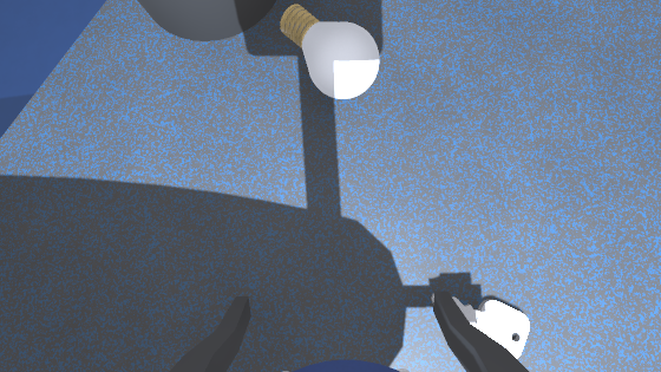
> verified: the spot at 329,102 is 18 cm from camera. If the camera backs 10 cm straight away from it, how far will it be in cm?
28 cm.
